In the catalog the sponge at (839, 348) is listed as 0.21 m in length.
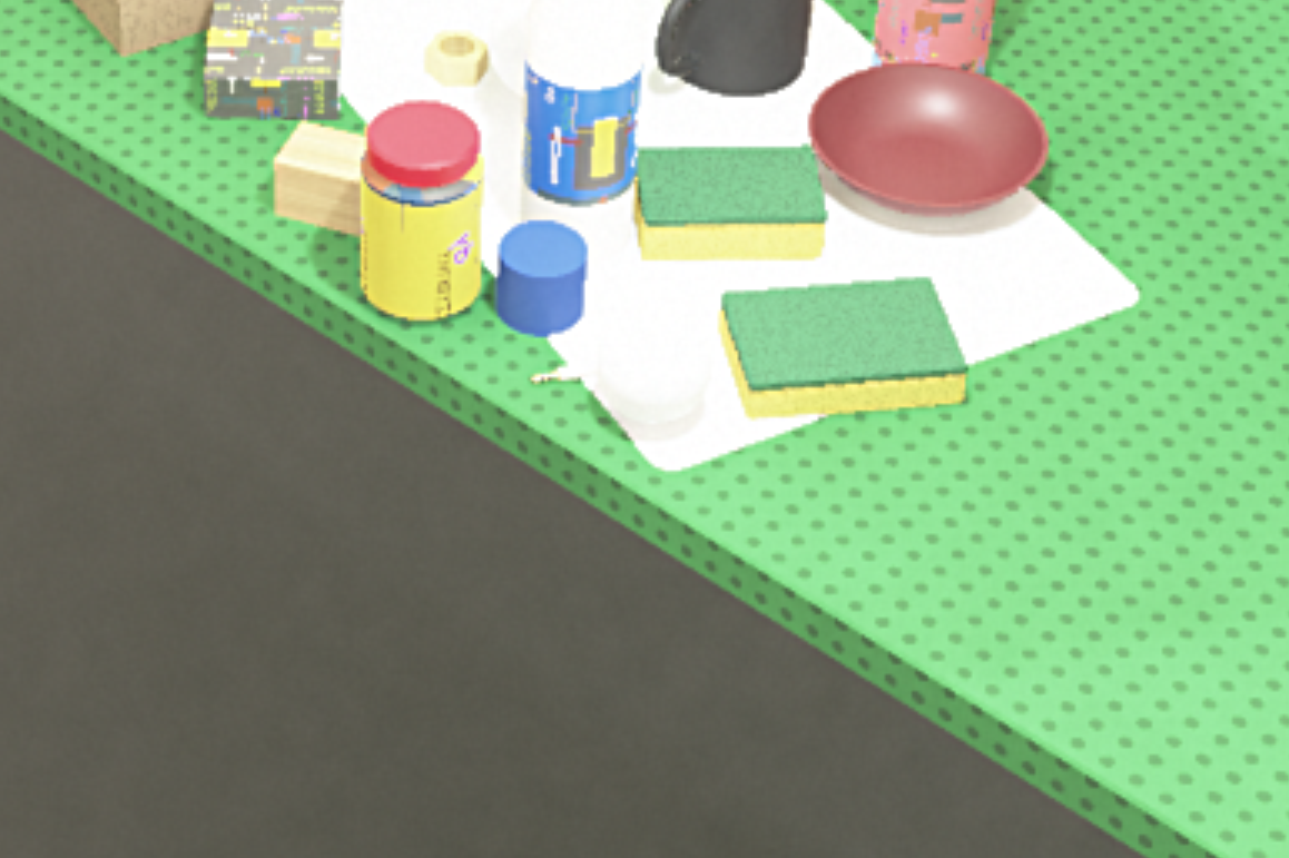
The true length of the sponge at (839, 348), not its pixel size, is 0.21 m.
